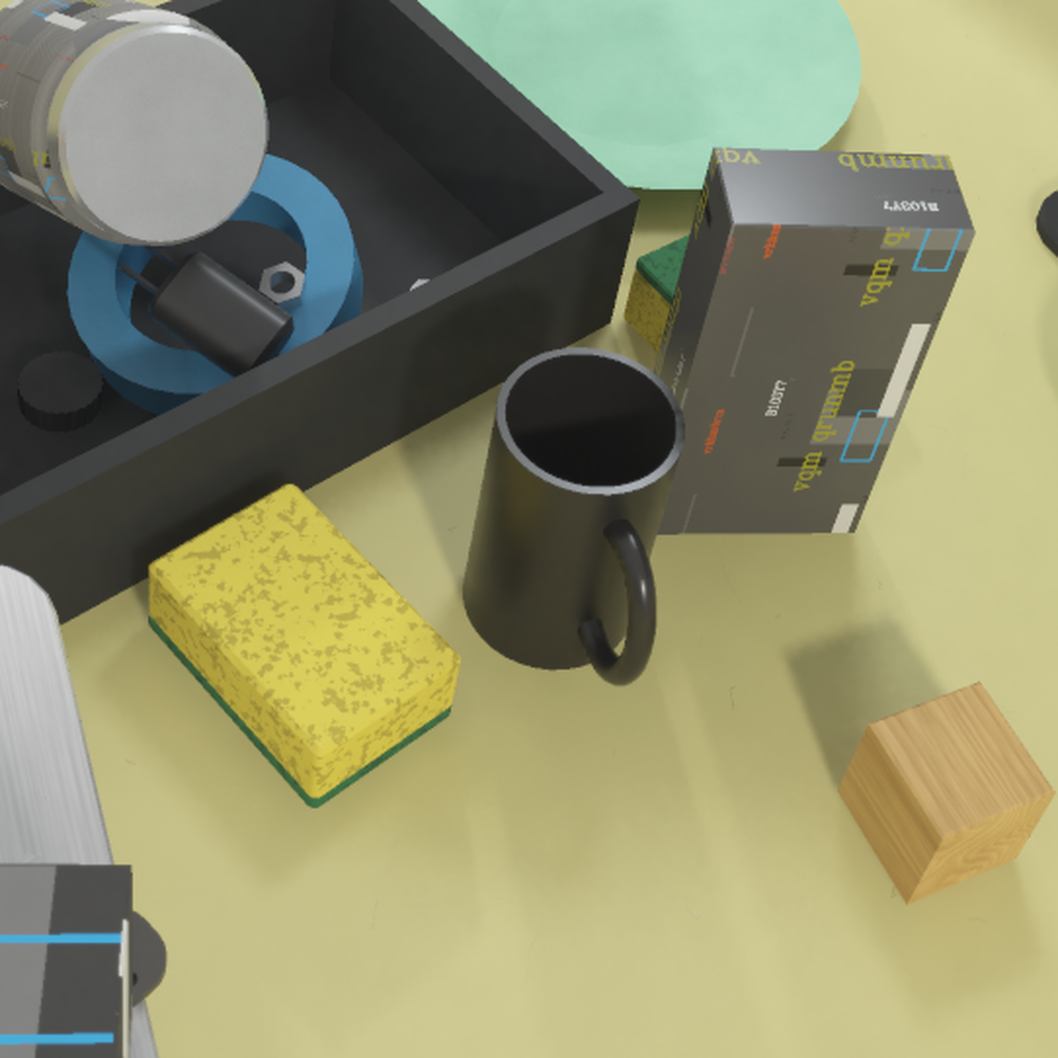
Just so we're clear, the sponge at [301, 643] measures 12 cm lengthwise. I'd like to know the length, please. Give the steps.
True size = 12.0 cm (as stated)
There's nothing to calculate: the length is 12.0 cm.
